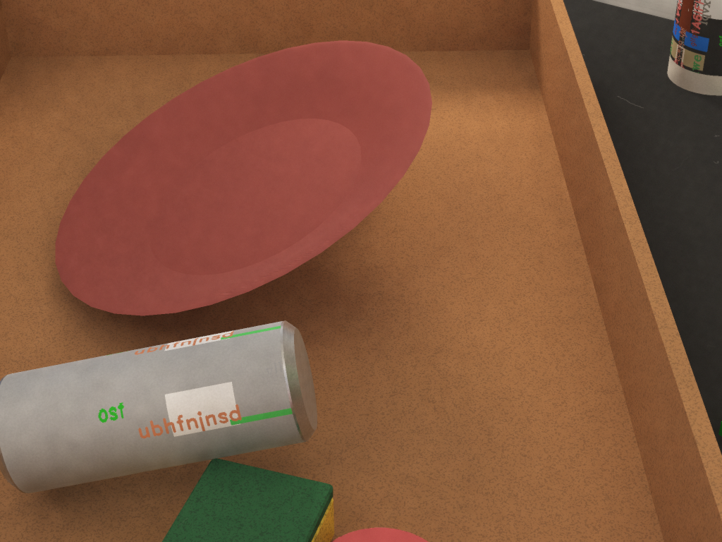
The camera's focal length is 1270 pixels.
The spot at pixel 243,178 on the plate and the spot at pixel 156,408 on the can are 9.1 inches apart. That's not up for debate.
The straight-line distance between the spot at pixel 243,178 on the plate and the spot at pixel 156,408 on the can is 9.1 inches.
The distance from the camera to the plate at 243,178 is 28.8 inches.
